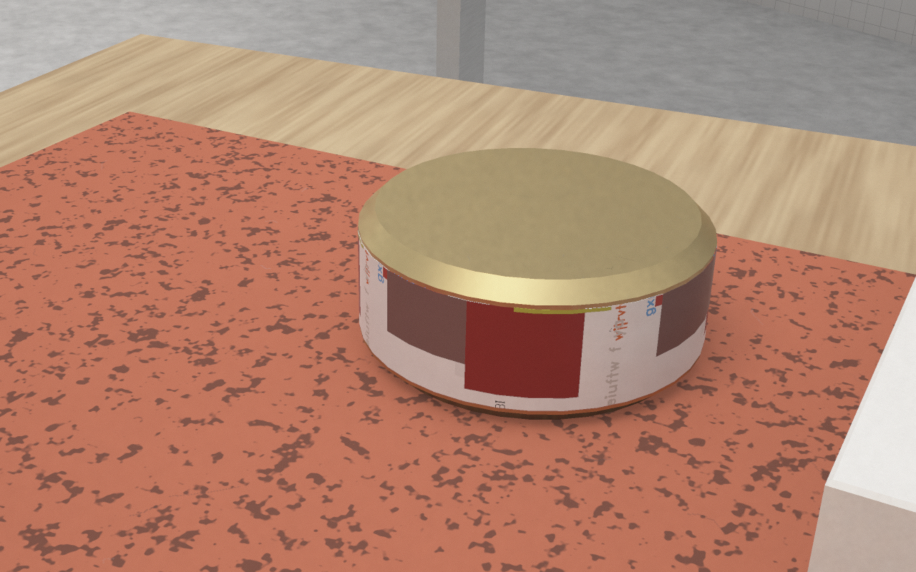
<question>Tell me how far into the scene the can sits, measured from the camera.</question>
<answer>Approximately 25.1 cm.</answer>
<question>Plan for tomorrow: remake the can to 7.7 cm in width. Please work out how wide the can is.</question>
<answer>I'd estimate 8.1 cm.</answer>
